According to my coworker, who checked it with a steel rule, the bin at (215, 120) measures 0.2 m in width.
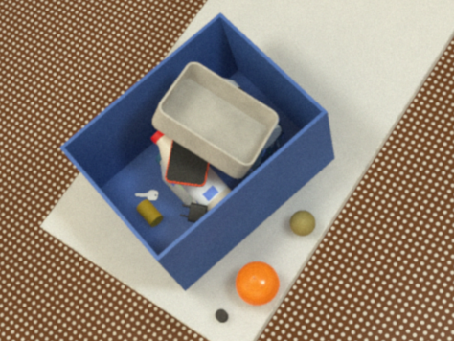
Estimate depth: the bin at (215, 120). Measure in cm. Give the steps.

Physical size ≈ 20.0 cm (as stated)
Edge pixels: (168, 90), (261, 148)
Apparent size = √((261 - 168)² + (148 - 90)²) = 110 px
Focal length ≈ 850 px
Distance from the camera = focal length · physical size / apparent size = 850 · 20.0 / 110 = 154.5 cm
